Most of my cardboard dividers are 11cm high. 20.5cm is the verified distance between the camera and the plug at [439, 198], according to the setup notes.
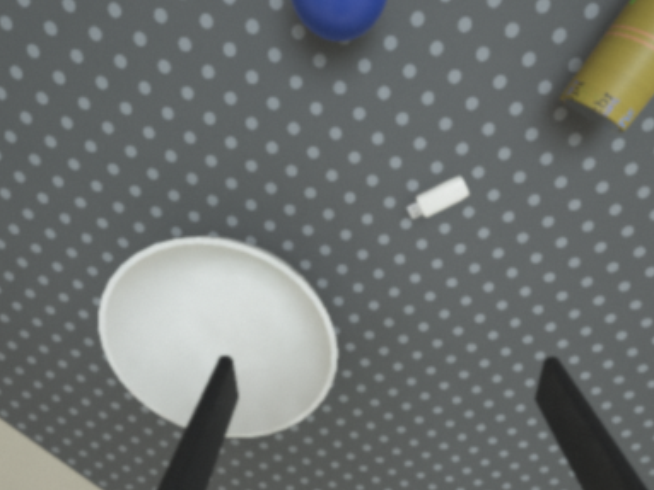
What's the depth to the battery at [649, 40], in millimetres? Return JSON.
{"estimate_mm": 153}
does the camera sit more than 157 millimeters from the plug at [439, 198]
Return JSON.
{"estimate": true}
